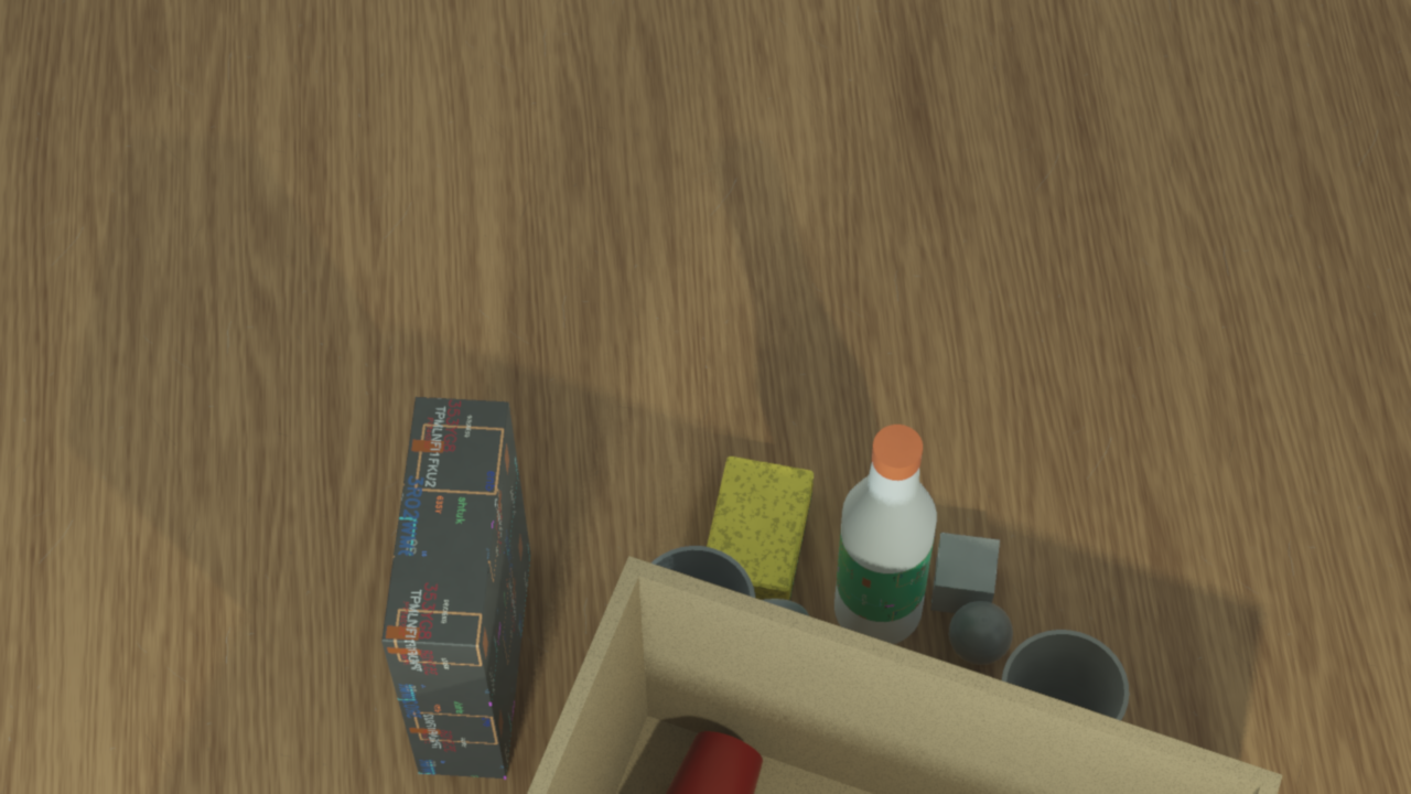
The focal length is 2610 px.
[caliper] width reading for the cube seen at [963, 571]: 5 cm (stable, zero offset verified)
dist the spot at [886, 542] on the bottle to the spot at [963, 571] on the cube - 16 cm
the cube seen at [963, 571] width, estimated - 5 cm
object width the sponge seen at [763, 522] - 8 cm
